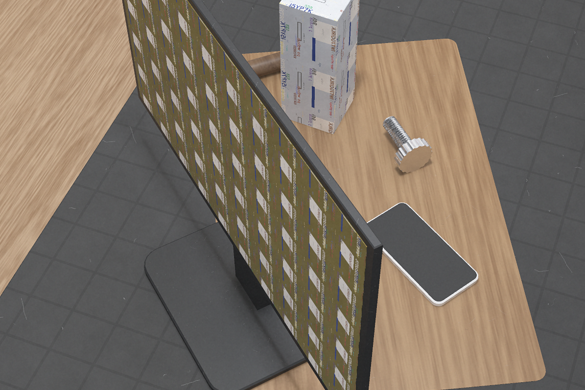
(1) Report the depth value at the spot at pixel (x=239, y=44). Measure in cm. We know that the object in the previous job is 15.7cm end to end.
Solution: ~155cm
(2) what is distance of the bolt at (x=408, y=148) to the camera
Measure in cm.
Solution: ~137.1cm
